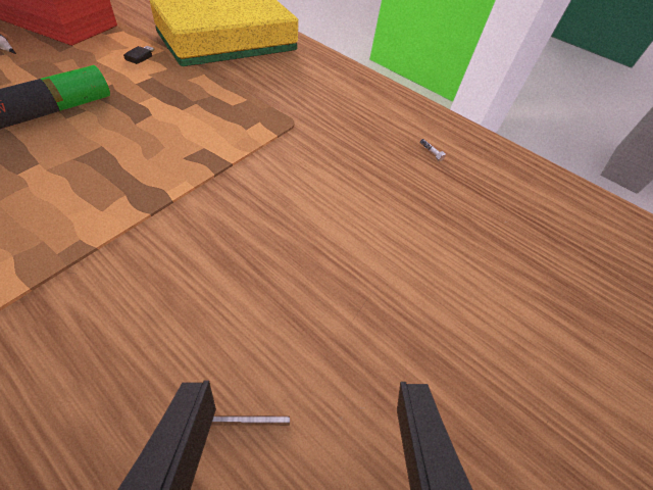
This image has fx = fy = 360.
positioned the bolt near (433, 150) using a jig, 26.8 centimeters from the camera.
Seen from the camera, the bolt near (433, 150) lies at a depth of 26.8 centimeters.
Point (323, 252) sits 20.3 centimeters from the camera.
